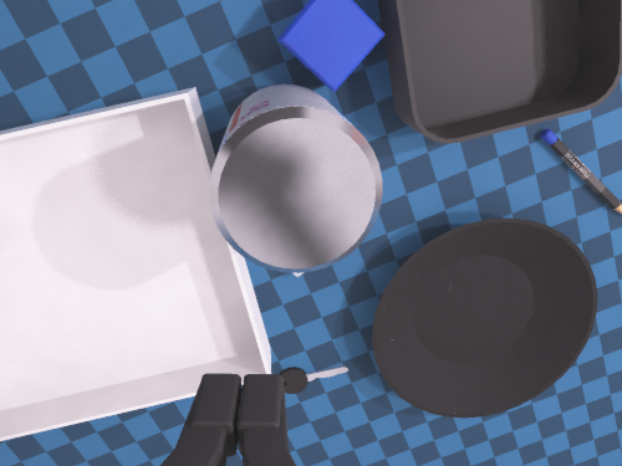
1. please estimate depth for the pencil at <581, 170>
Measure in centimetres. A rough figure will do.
roughly 33 cm
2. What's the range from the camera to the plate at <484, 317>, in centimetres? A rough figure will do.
roughly 36 cm
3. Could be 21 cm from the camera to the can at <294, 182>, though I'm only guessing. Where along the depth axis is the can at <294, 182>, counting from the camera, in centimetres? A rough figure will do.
roughly 20 cm
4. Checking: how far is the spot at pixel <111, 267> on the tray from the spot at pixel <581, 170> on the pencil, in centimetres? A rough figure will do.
roughly 32 cm
